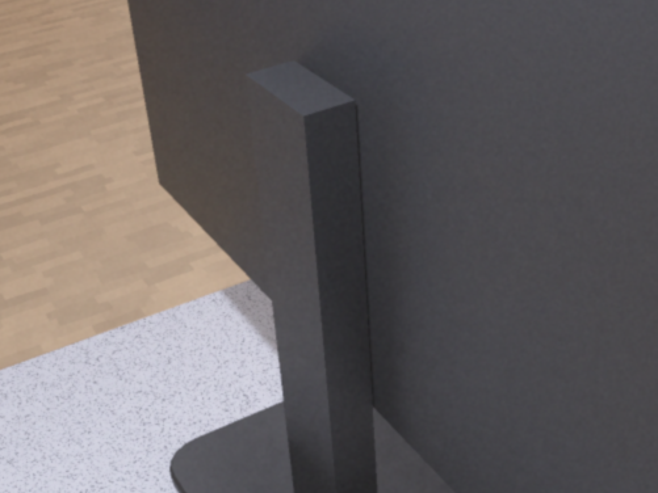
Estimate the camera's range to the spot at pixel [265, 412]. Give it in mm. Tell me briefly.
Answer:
The spot at pixel [265, 412] sits 693 millimetres from the camera.
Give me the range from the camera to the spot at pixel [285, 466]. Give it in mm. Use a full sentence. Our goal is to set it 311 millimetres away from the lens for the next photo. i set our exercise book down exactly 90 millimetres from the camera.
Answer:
Measured from the camera, the spot at pixel [285, 466] is 651 millimetres away.
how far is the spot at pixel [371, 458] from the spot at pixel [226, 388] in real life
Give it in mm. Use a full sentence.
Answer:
Measured in 3D, the distance from the spot at pixel [226, 388] to the spot at pixel [371, 458] is 194 millimetres.
